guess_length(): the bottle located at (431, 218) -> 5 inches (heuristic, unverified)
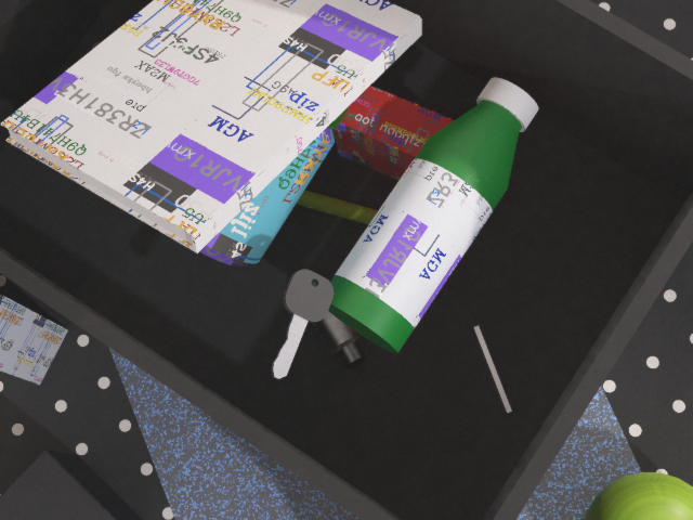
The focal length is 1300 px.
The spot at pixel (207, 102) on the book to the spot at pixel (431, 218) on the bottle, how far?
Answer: 4.9 inches.
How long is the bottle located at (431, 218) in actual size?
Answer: 5.9 inches.
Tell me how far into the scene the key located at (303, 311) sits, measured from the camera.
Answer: 25.1 inches.
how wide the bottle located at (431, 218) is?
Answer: 1.9 inches.
